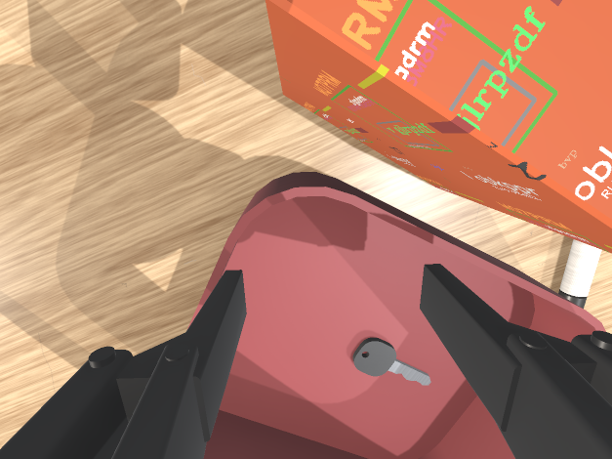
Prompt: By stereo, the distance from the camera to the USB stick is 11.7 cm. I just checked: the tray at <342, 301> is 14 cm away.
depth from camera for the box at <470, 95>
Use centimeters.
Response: 3.6

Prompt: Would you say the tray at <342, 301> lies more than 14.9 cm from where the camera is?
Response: no

